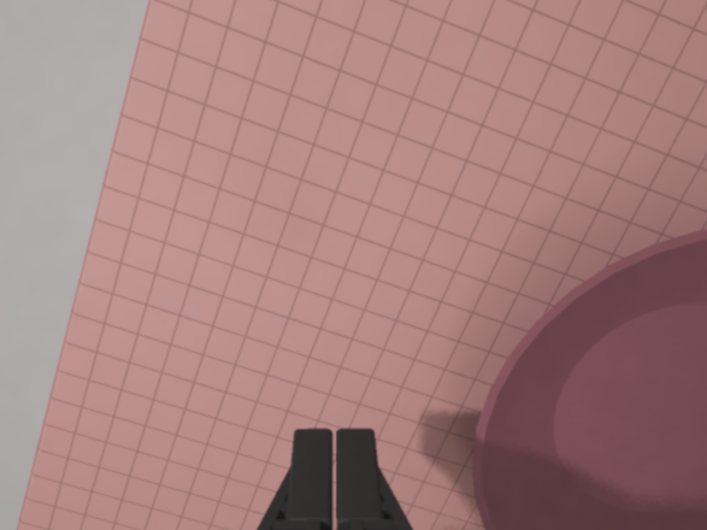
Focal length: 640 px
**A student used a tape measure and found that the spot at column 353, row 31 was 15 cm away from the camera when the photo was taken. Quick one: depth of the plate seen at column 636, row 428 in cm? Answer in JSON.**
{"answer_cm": 19}

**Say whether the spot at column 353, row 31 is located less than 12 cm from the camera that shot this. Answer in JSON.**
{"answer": false}

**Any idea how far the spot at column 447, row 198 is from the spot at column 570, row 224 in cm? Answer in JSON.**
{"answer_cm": 3}

